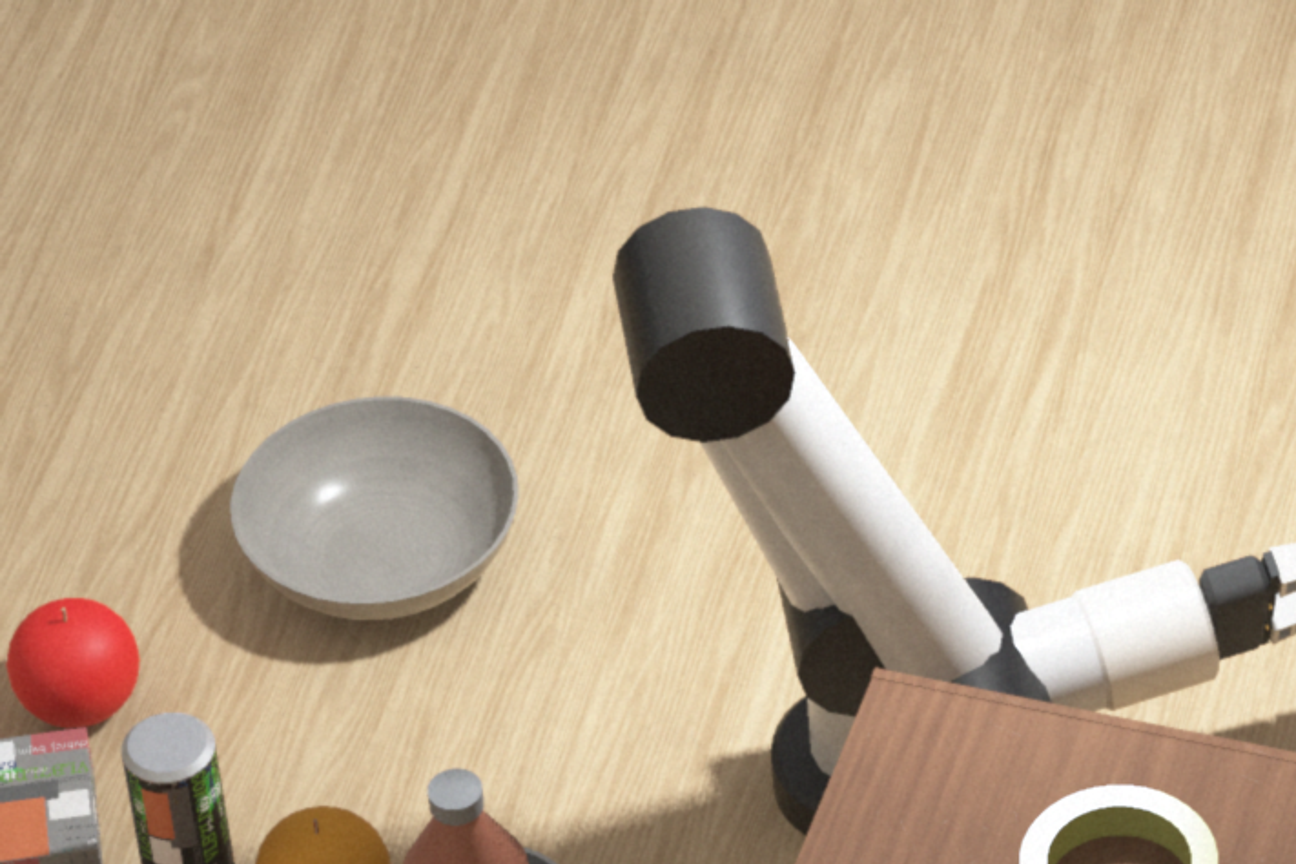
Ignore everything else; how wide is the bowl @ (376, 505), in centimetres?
17cm
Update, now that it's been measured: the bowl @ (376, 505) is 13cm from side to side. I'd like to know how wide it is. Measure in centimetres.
13cm wide.
